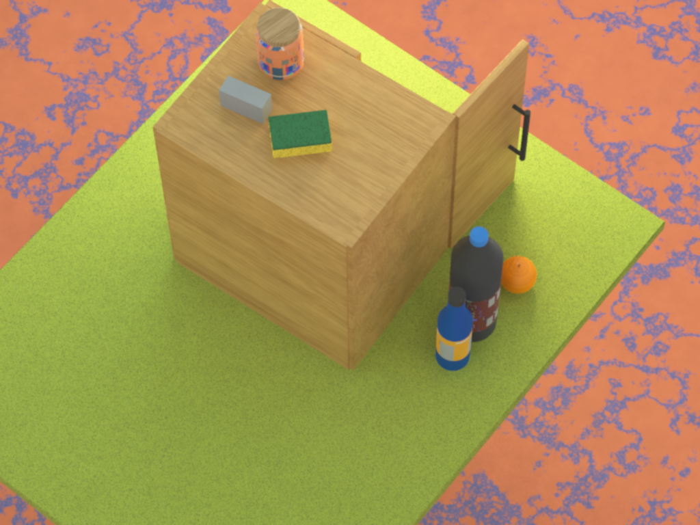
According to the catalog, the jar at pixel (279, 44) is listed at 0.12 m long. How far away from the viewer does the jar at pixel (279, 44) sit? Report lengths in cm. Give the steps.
Actual size: about 12.0 cm (your figure)
Opposite edges: (278, 7), (281, 79)
Size in the image = sqrt((281 - 278)^2 + (79 - 7)^2) = 72 px
Focal length: about 2270 px
Depth = focal length * actual size / size in the image = 2270 * 12.0 / 72 = 378.3 cm
